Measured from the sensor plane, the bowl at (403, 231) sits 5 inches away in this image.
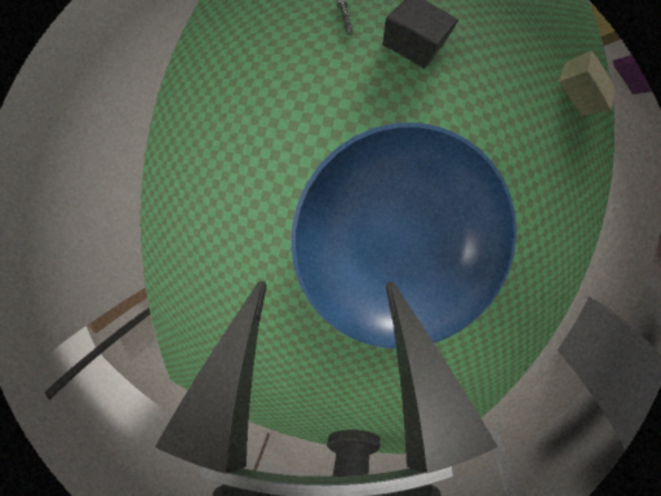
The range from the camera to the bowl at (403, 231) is 5 inches.
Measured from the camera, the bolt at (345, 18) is 3 inches away.
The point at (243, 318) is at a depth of 3 inches.
